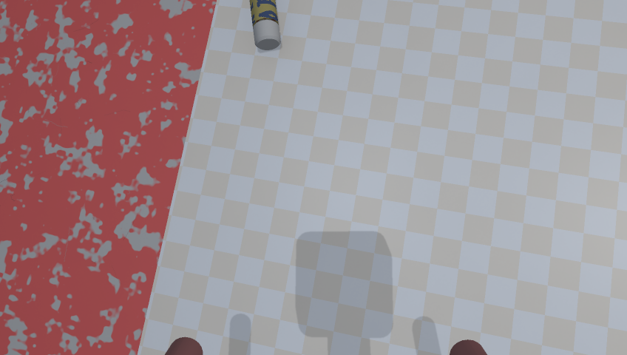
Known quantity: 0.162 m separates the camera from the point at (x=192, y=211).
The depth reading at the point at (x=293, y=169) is 0.16 m.
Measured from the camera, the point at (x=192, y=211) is 0.162 m away.
